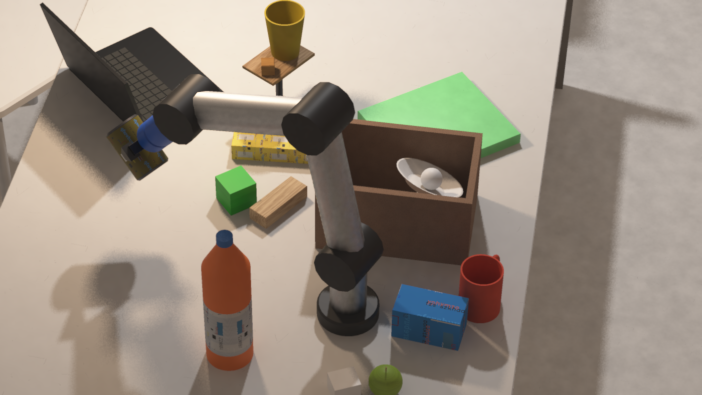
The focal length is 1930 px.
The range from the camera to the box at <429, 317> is 11.7ft.
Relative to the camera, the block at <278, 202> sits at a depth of 12.5ft.
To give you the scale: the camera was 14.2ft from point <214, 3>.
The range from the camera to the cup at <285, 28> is 12.8ft.
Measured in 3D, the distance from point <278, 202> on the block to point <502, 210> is 1.5ft.
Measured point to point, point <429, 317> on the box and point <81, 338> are 2.1ft apart.
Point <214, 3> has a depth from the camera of 14.2ft.
